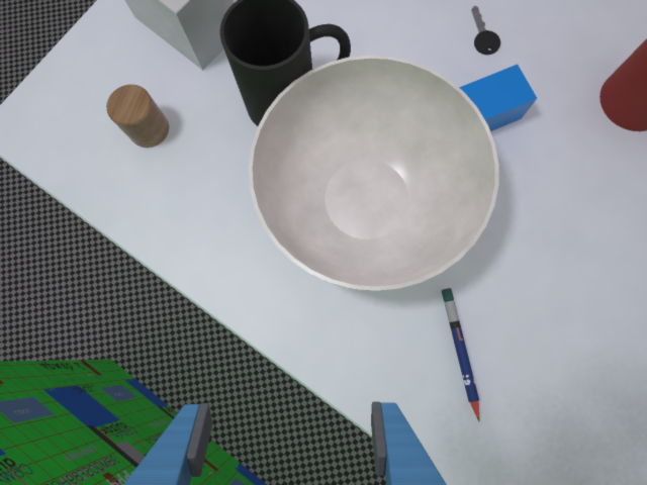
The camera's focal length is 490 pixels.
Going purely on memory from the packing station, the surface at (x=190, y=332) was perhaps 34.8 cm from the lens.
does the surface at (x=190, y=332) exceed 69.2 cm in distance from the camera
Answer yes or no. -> Yes.
